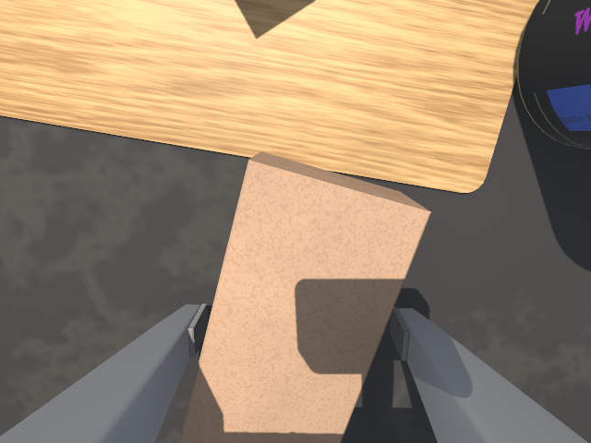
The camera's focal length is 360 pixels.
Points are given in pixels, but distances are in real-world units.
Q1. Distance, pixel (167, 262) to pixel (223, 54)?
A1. 9.6 cm

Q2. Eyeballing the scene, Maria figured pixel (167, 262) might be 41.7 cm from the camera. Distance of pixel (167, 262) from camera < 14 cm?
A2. no

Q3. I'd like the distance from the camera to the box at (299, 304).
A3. 12.8 cm

